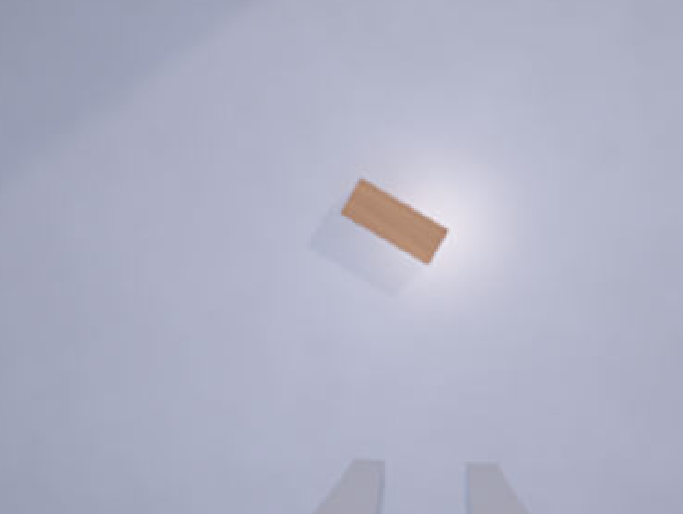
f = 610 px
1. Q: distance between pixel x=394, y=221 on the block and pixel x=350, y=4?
roughly 151 mm
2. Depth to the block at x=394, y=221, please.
roughly 396 mm
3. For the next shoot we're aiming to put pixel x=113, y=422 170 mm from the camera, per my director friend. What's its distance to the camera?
roughly 454 mm
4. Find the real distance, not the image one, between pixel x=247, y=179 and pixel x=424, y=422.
roughly 206 mm
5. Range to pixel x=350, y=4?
roughly 412 mm
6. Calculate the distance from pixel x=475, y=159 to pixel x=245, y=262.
roughly 173 mm
